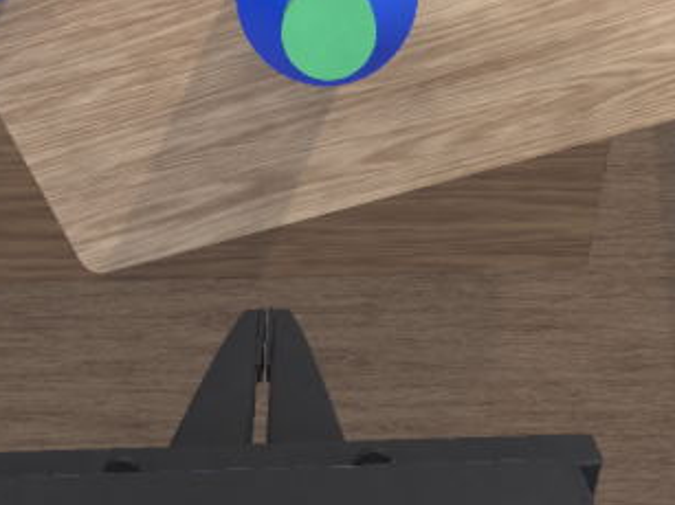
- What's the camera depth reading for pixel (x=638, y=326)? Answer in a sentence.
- The distance from the camera to pixel (x=638, y=326) is 61.9 inches.
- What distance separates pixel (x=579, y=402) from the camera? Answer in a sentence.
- The range from the camera to pixel (x=579, y=402) is 66.1 inches.
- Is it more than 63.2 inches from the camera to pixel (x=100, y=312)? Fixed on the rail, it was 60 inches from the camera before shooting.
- Nope.
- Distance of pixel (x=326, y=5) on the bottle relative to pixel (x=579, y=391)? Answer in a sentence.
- From pixel (x=326, y=5) on the bottle to pixel (x=579, y=391) it is 61.7 inches.
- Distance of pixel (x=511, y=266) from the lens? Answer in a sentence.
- The distance from the camera to pixel (x=511, y=266) is 19.1 inches.
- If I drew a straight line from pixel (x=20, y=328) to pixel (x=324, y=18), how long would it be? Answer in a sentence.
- The Euclidean distance from pixel (x=20, y=328) to pixel (x=324, y=18) measures 57.8 inches.
